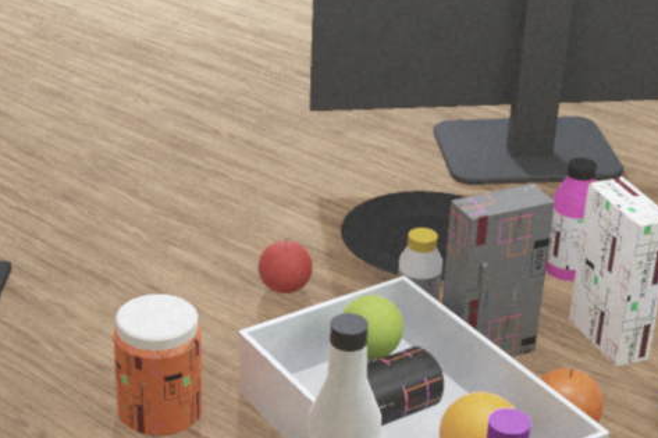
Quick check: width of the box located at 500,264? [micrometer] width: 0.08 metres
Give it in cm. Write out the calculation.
True span = 8.0 cm (your figure)
No estimate is needed, so the answer is 8.0 cm.
